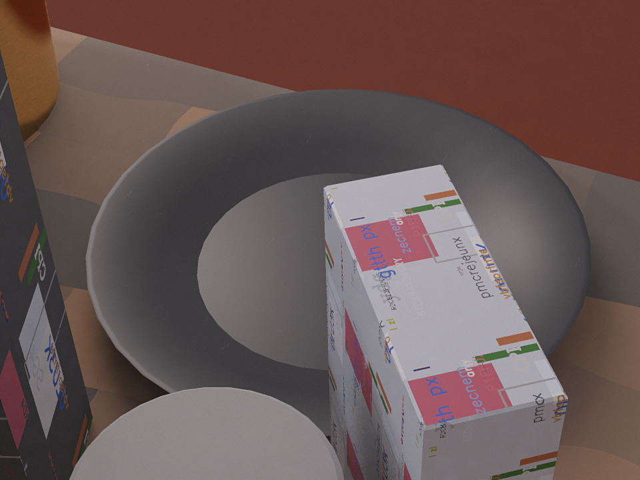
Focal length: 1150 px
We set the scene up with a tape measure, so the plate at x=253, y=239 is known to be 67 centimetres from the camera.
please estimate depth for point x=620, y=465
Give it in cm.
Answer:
Depth: 55 centimetres.
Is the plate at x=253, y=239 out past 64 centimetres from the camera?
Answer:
yes
